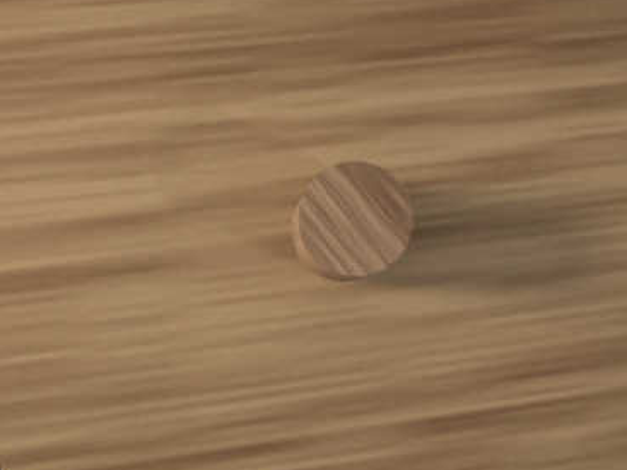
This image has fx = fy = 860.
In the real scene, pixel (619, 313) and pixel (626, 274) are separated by 0.4 in, point to point.
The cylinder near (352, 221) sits 7.8 in from the camera.
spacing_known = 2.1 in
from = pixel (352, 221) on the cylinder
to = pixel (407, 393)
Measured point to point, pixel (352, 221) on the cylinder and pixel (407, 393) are 2.1 in apart.
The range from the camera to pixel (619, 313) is 9.1 in.
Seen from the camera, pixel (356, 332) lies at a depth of 8.9 in.
